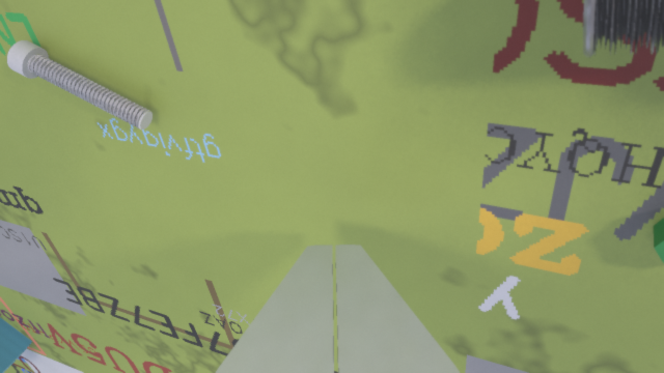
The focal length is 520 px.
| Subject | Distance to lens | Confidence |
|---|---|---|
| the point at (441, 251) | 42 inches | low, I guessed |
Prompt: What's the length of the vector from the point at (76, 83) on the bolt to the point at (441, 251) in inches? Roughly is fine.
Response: 4

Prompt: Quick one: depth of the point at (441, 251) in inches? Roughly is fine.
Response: 5

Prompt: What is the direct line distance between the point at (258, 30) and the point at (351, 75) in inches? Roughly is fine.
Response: 1

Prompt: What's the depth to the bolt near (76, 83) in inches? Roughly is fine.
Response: 6

